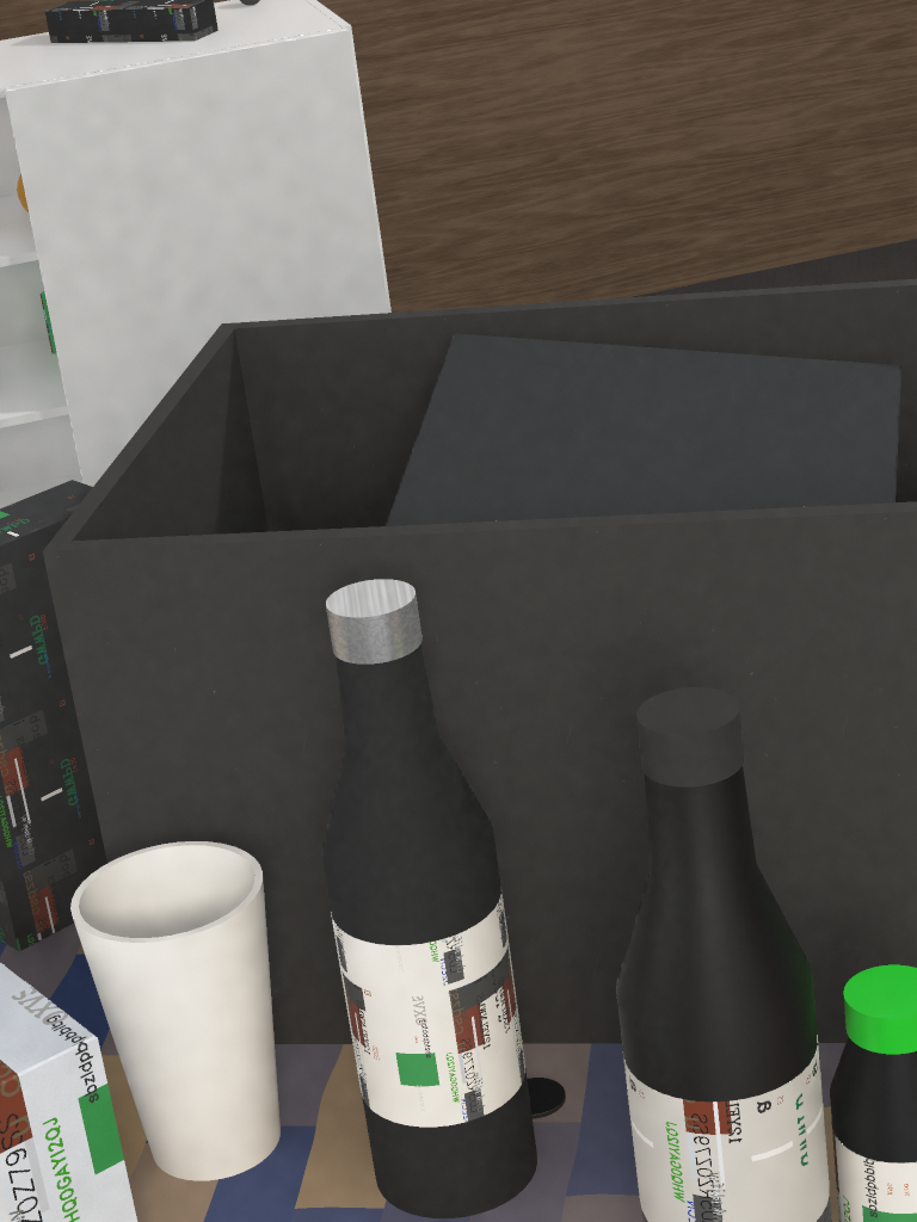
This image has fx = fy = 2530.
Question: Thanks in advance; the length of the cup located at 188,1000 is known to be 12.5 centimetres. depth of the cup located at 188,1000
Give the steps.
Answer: Physical size ≈ 12.5 cm (from the question)
Opposite edges: (151, 847), (257, 1164)
Size in the image = √((257 − 151)² + (1164 − 847)²) = 334 px
Depth = focal length × physical size / size in the image = 2530 × 12.5 / 334 = 94.7 cm
